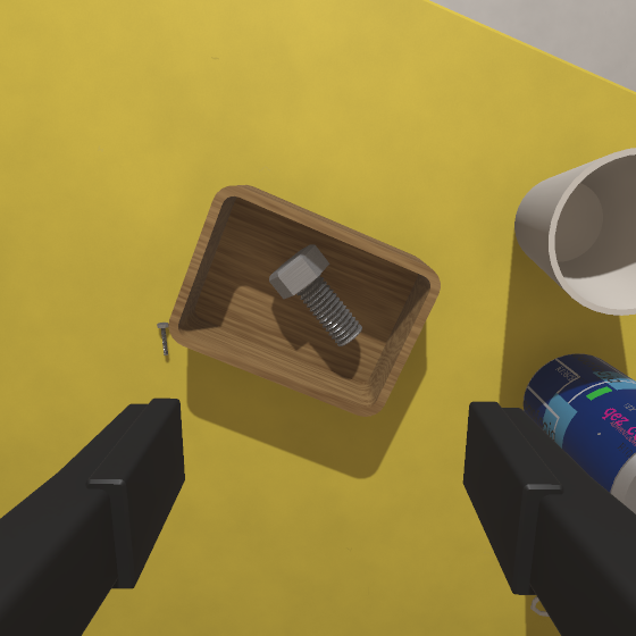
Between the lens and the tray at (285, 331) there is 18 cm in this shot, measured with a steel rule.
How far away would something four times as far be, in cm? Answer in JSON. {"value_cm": 72}
